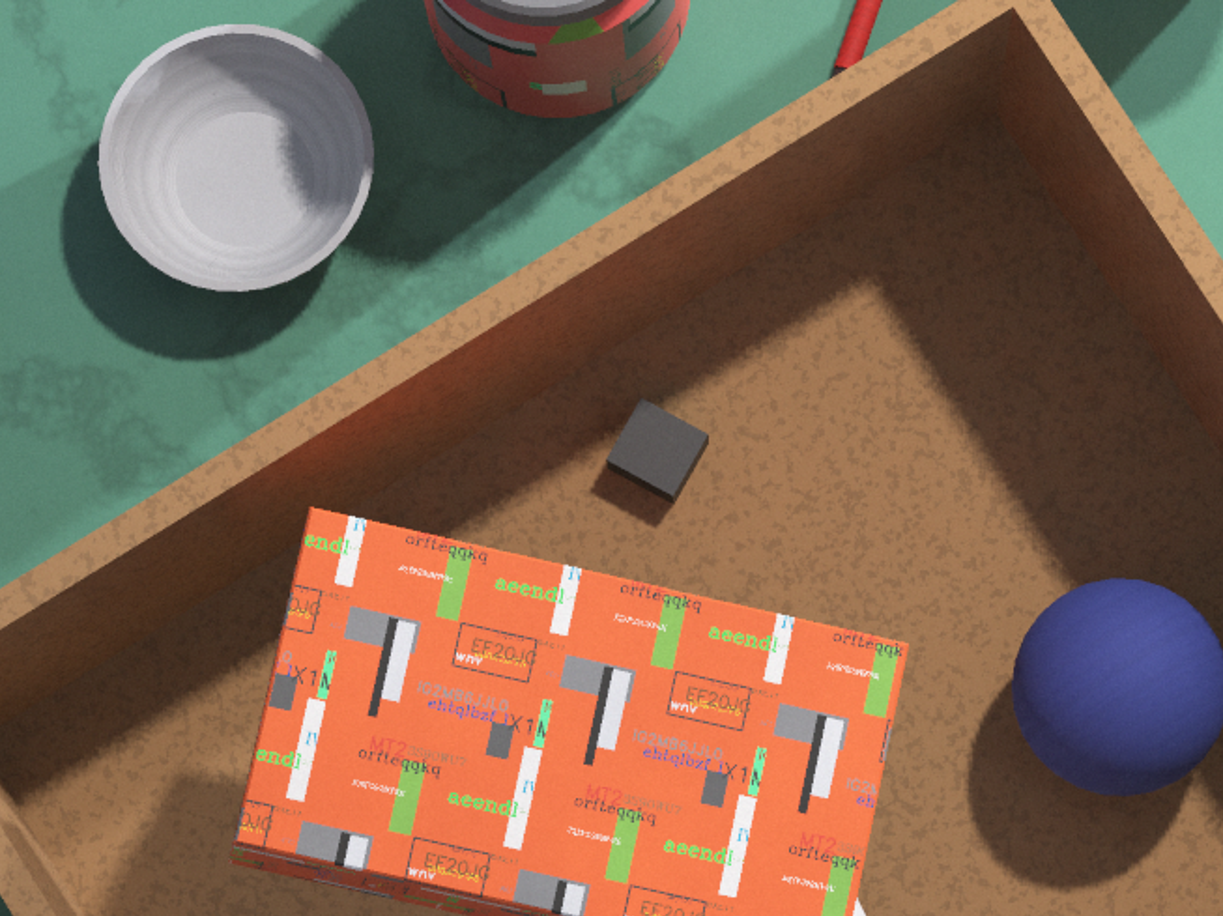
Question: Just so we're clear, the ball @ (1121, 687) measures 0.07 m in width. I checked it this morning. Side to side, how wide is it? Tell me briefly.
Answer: 0.07 m wide.

